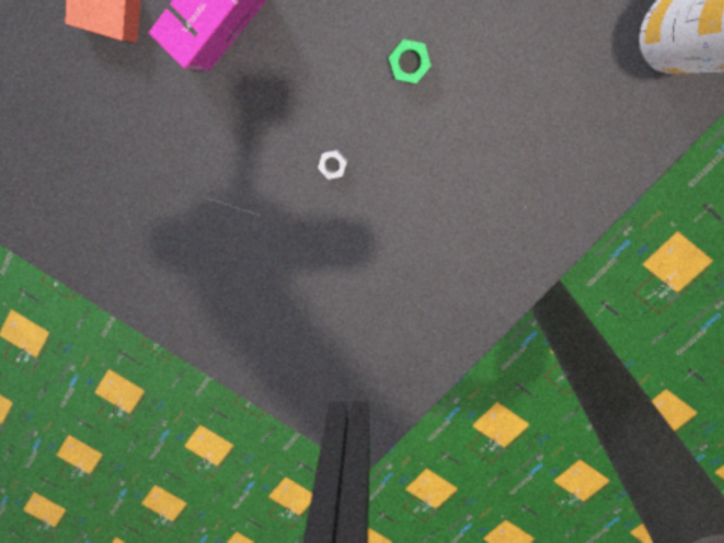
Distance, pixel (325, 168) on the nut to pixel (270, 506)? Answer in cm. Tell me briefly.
Straight-line distance, pixel (325, 168) on the nut to pixel (270, 506): 144.9 centimeters.
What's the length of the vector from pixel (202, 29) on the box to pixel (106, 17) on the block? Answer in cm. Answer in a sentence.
The straight-line distance between pixel (202, 29) on the box and pixel (106, 17) on the block is 8.3 centimeters.
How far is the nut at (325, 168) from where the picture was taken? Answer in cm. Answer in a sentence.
The distance from the camera to the nut at (325, 168) is 37.5 centimeters.
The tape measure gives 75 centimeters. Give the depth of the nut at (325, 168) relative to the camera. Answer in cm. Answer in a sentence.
The distance from the camera to the nut at (325, 168) is 75 centimeters.
